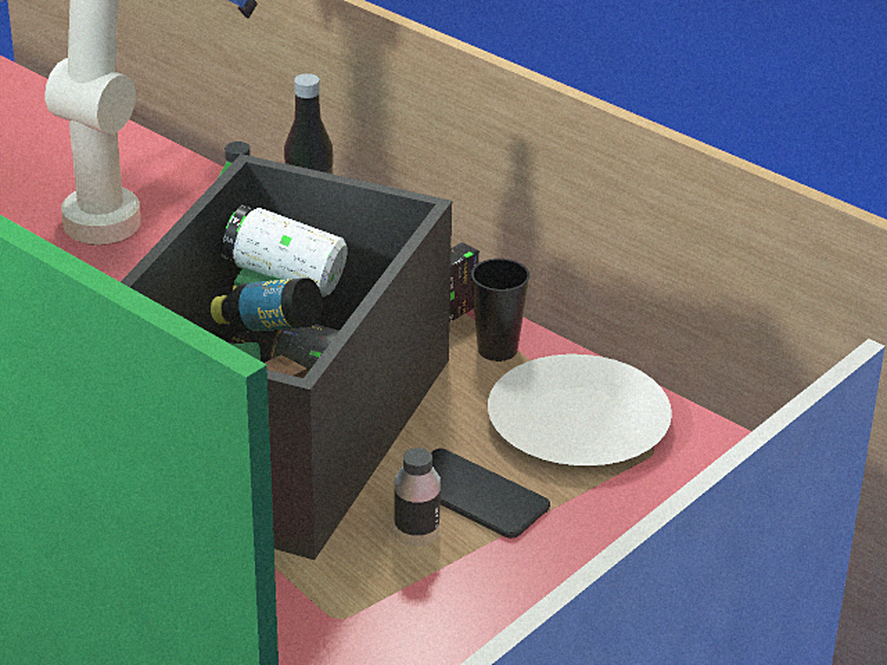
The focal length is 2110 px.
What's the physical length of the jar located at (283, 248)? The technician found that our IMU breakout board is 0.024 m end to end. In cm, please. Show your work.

Depth ≈ 232.8 cm
Opposite edges: (227, 229), (341, 270)
Size in pixels = sqrt((341 - 227)^2 + (270 - 229)^2) = 121 px
Physical size = depth * size in pixels / focal length = 232.8 * 121 / 2110 = 13.4 cm
